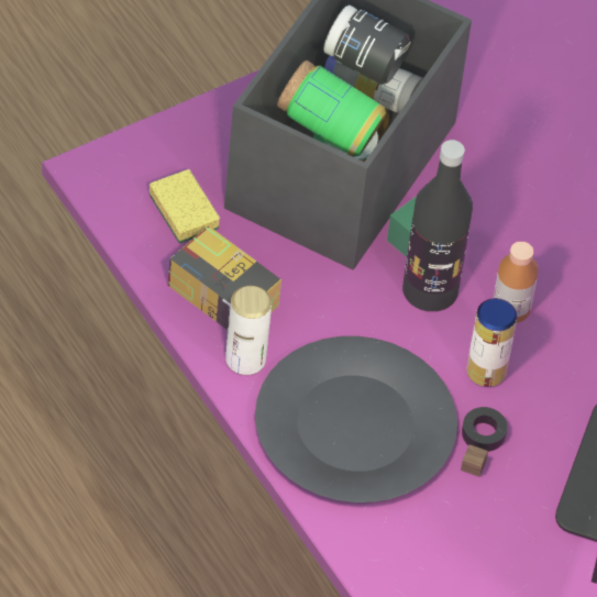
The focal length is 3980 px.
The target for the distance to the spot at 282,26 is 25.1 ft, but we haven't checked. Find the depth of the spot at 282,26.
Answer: 22 ft
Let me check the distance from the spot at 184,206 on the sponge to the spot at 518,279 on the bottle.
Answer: 1.5 ft
